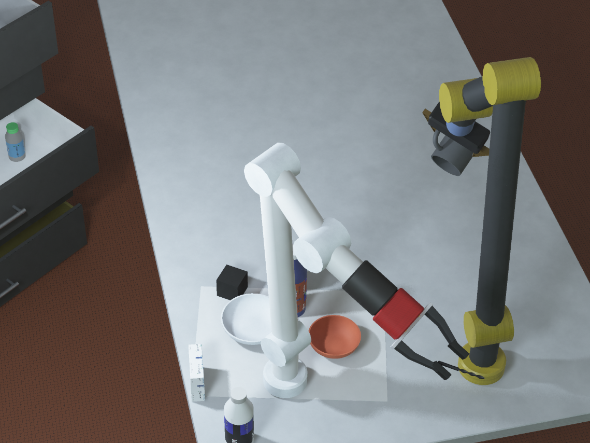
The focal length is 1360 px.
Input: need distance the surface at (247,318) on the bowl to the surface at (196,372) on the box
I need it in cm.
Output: around 23 centimeters
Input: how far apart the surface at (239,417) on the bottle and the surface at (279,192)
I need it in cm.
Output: around 47 centimeters
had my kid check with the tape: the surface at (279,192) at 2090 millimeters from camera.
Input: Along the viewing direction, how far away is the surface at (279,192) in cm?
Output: 209 centimeters
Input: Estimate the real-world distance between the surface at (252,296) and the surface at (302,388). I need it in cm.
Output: around 23 centimeters
